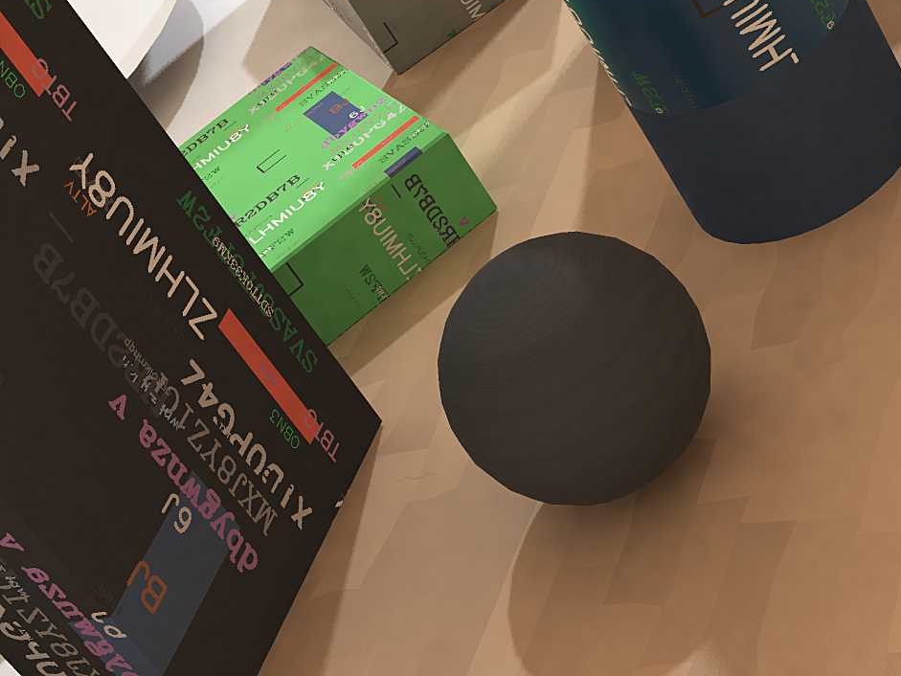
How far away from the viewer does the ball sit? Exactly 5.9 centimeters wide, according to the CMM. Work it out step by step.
Actual size ≈ 5.9 cm (given)
Edge pixels: (438, 368), (709, 368)
Size in pixels = 709 - 438 = 271 px
Focal length ≈ 2270 px
Distance from the camera = focal length · actual size / size in pixels = 2270 · 5.9 / 271 = 49.4 cm
